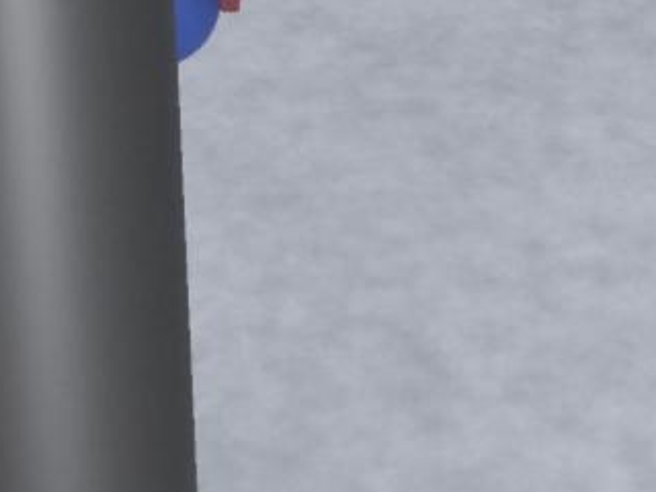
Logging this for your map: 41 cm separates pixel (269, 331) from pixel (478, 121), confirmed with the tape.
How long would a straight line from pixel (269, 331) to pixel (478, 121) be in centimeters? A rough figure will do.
41 cm.

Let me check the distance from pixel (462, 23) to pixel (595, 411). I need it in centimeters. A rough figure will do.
66 cm.

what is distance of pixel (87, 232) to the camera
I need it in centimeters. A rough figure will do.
32 cm.

